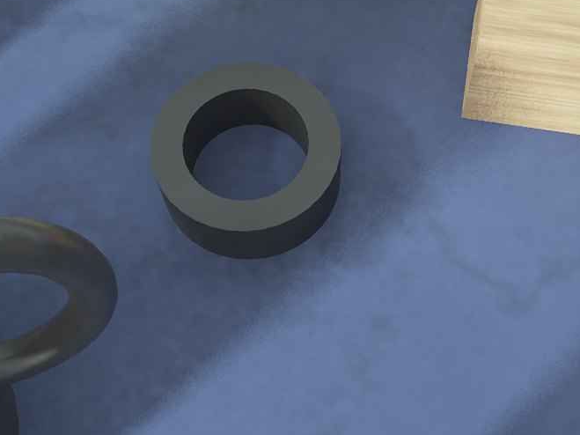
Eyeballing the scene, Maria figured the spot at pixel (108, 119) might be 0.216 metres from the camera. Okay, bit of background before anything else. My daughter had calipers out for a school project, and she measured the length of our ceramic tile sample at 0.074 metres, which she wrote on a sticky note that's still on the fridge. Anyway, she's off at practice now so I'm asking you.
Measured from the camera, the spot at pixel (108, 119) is 0.269 metres away.
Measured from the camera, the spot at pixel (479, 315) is 0.242 metres away.
